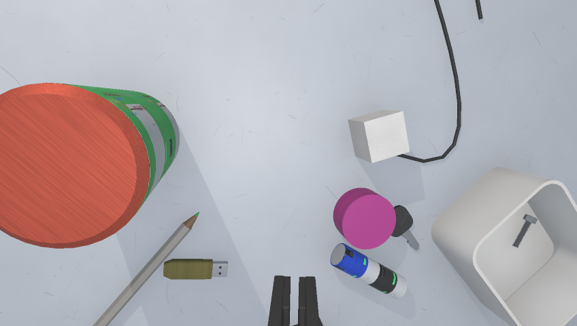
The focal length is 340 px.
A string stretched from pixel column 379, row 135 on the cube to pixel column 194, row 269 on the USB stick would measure 17.6 cm.
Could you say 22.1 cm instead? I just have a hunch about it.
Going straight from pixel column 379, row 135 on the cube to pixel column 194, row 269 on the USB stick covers 17.6 cm.
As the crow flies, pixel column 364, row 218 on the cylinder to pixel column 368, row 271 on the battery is 4.8 cm.
